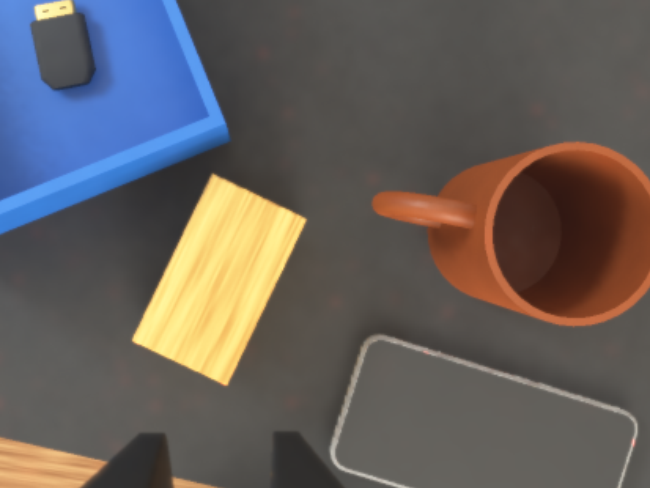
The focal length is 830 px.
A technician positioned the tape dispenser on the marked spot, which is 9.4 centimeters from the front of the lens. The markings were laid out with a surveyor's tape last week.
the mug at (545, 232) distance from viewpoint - 42.1 centimeters
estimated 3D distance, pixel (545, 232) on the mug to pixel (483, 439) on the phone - 10.8 centimeters
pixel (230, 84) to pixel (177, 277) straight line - 10.8 centimeters
